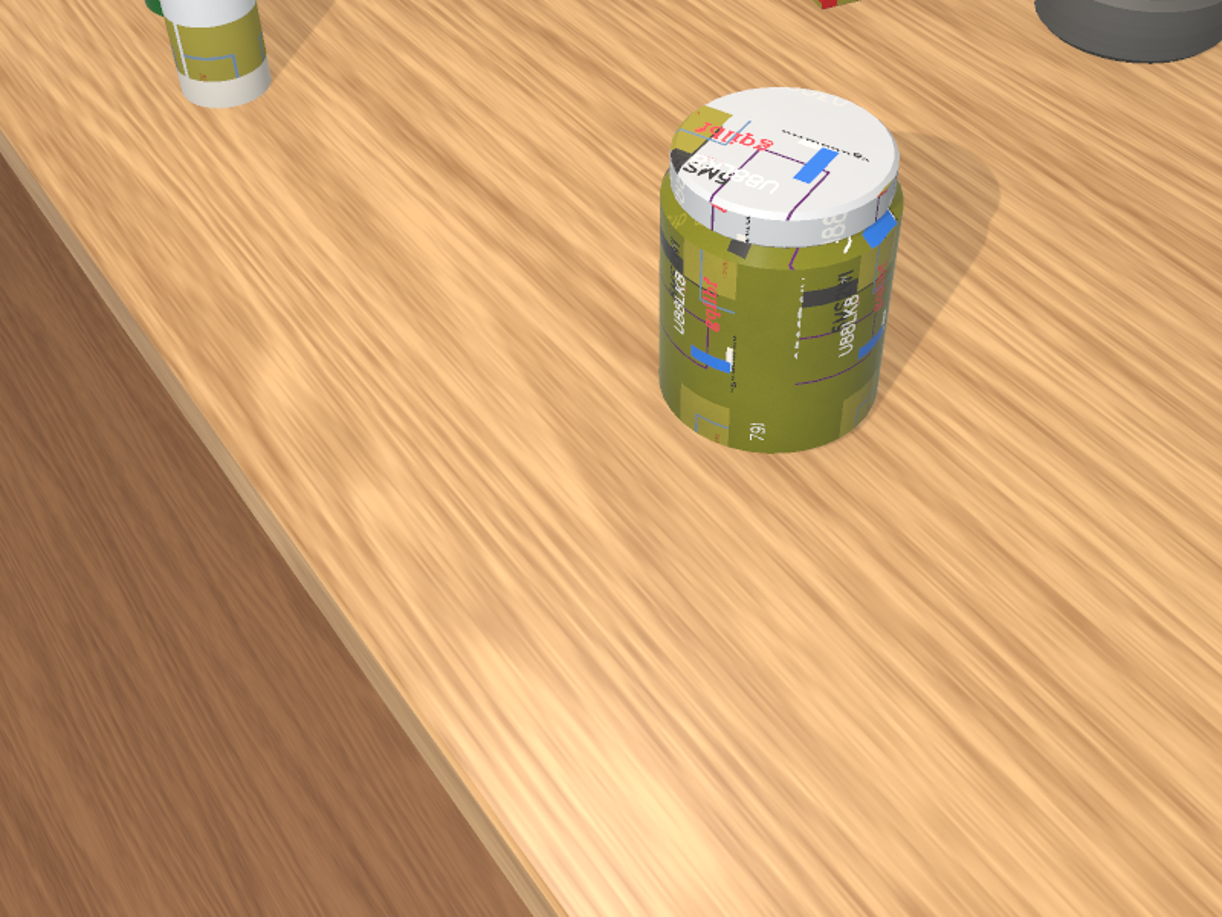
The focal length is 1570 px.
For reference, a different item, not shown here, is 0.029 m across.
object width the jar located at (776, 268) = 0.083 m.
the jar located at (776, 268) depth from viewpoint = 0.534 m.
